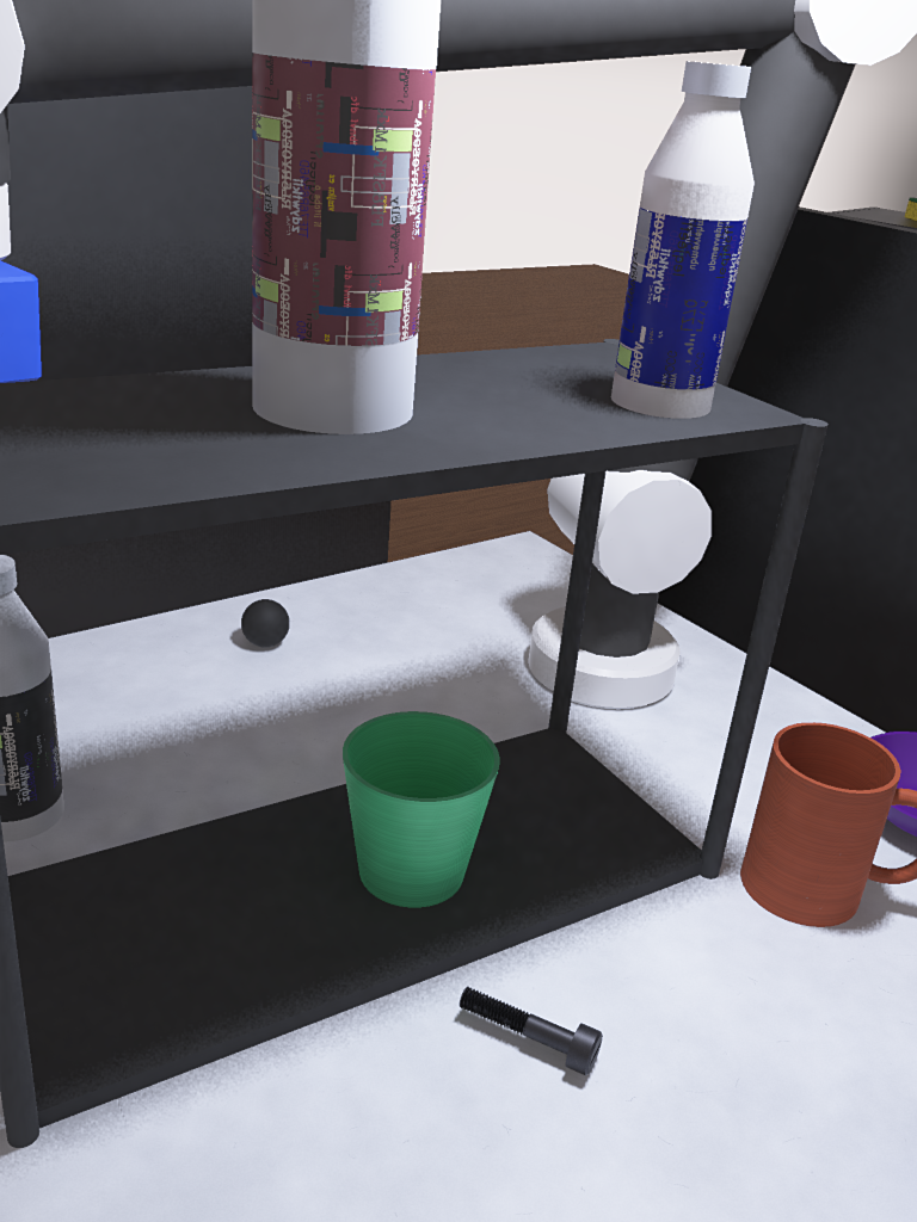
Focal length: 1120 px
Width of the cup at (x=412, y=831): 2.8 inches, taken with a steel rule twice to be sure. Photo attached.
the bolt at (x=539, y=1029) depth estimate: 20.6 inches
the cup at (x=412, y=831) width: 2.8 inches
